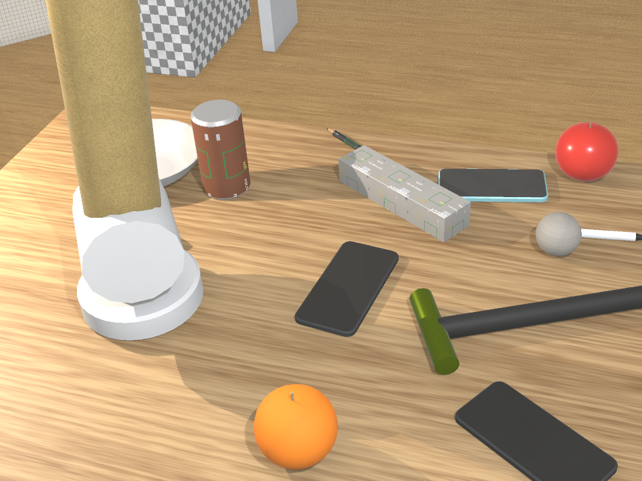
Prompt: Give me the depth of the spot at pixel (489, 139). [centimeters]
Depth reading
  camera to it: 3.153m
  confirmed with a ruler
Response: 315.3 cm

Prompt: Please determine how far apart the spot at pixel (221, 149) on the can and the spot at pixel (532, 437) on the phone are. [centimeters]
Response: 60.4 cm

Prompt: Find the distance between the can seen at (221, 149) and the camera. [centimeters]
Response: 127.5 cm

